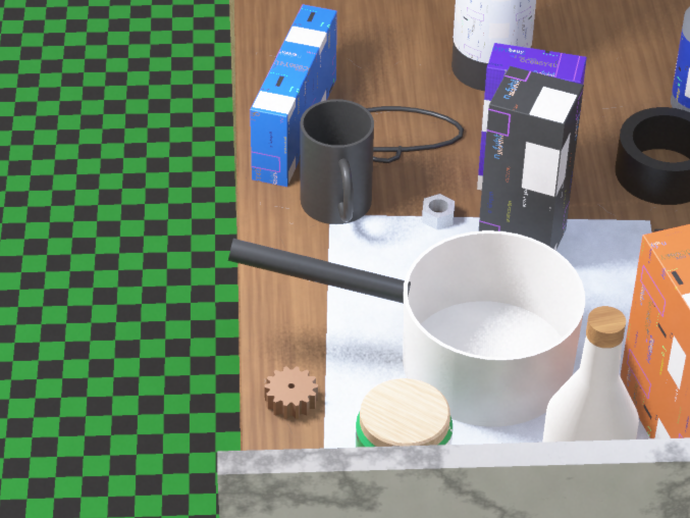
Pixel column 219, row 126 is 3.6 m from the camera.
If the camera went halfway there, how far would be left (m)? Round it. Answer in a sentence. It works out to 1.8 m.
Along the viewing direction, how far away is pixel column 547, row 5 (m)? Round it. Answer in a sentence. Along the camera's viewing axis, pixel column 547, row 5 is 2.4 m out.
